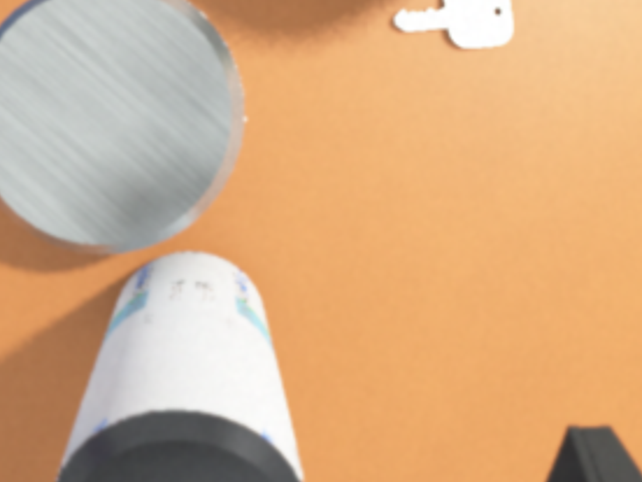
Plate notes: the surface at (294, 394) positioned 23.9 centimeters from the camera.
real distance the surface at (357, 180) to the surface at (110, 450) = 13.2 centimeters
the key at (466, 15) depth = 21.7 centimeters
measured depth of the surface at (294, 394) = 23.9 centimeters
